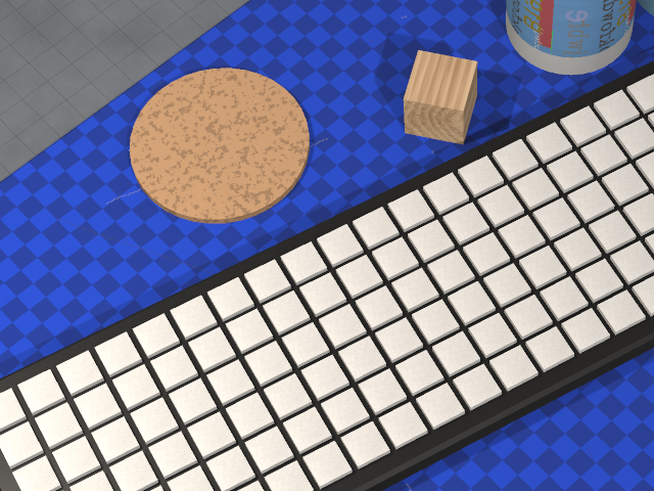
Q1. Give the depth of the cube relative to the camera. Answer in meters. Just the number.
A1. 0.954

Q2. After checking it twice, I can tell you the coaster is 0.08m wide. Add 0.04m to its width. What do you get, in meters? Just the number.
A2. 0.12

